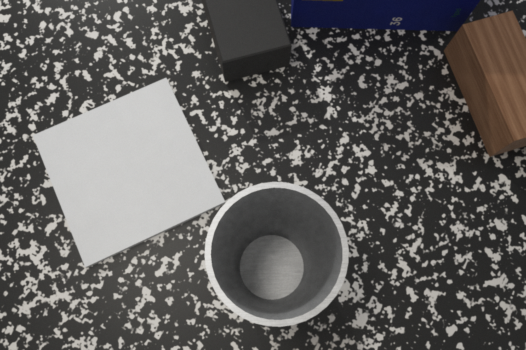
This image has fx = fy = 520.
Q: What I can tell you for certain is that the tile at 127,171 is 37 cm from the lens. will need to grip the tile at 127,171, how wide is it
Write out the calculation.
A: Distance from the camera ≈ 37.0 cm (your figure)
Edges: (59, 201), (194, 138)
Span in the image = √((194 - 59)² + (201 - 138)²) = 149 px
Actual span = distance from the camera · span in the image / focal length = 37.0 · 149 / 520 = 10.6 cm
